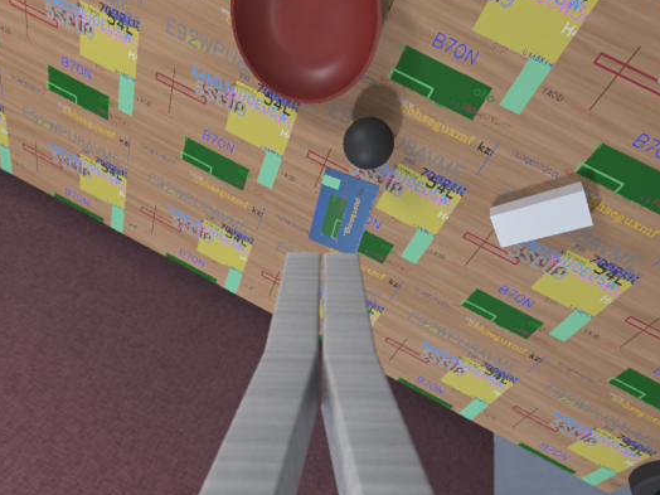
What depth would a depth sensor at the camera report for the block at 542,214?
35.2cm
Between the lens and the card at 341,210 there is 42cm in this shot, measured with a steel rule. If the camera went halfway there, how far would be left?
21cm
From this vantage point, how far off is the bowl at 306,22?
33.7cm
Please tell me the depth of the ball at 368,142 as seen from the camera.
33.5cm
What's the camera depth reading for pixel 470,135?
34.9cm
